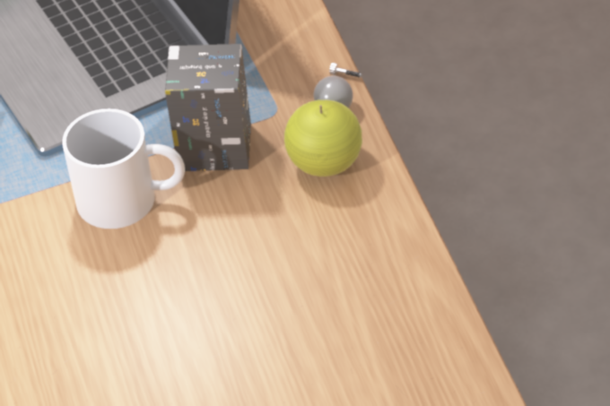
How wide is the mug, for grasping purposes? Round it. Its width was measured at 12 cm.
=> I'll go with the given 12 cm.
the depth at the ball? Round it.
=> It's 209 cm away.
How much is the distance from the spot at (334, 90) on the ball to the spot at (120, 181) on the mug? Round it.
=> I get 26 cm.
